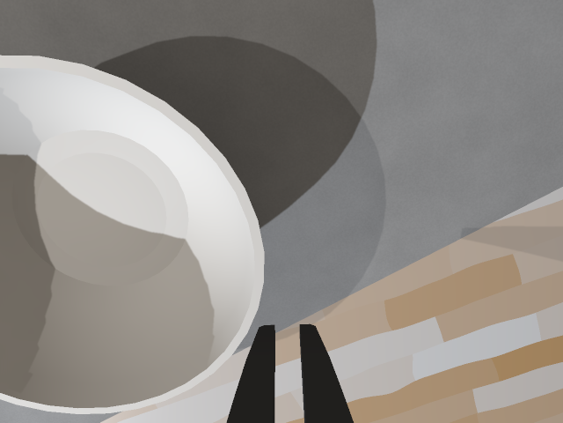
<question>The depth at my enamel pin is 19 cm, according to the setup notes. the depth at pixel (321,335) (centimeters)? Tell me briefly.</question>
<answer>Approximately 20.8 cm.</answer>
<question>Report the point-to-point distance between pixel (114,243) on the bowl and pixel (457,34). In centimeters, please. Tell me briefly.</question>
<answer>Around 14.9 cm.</answer>
